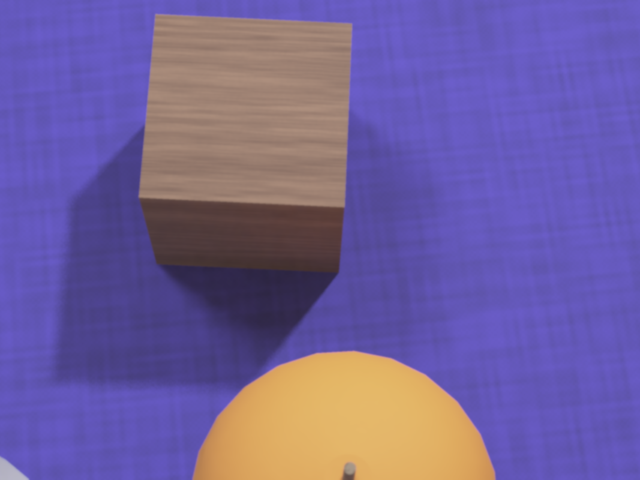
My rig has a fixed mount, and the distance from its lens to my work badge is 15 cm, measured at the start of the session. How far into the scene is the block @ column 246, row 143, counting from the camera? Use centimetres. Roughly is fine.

35

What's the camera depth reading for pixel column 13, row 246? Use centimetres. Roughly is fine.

39

